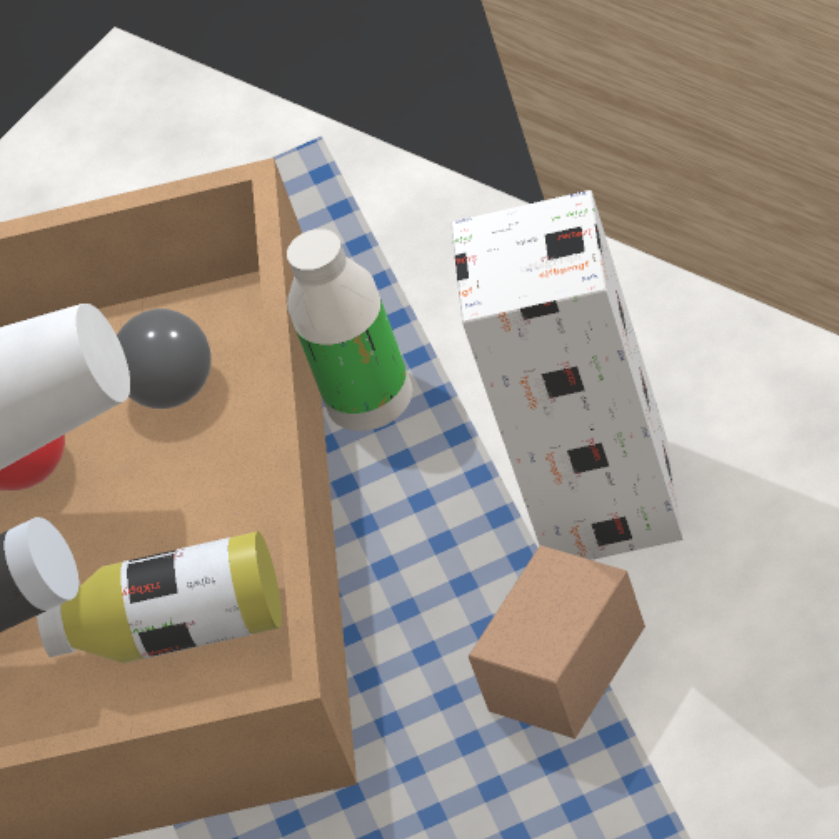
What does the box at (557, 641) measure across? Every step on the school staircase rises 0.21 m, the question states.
The span of the box at (557, 641) from edge to edge is 0.07 m.
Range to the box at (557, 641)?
The box at (557, 641) has a depth from the camera of 2.23 m.
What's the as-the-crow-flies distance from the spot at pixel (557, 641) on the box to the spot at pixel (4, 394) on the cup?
The Euclidean distance from the spot at pixel (557, 641) on the box to the spot at pixel (4, 394) on the cup measures 0.34 m.
